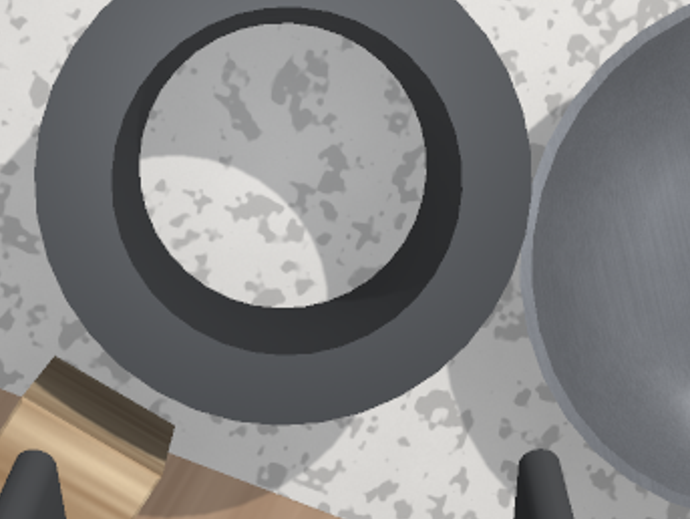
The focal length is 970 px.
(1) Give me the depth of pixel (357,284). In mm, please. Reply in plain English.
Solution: The range from the camera to pixel (357,284) is 265 mm.
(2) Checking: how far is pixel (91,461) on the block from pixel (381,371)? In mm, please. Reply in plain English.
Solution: A straight line from pixel (91,461) on the block to pixel (381,371) would be 70 mm long.
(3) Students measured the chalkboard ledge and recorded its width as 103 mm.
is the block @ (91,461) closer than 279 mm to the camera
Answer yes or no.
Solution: yes
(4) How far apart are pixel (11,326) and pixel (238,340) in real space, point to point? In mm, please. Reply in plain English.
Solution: Measured in 3D, the distance from pixel (11,326) to pixel (238,340) is 73 mm.
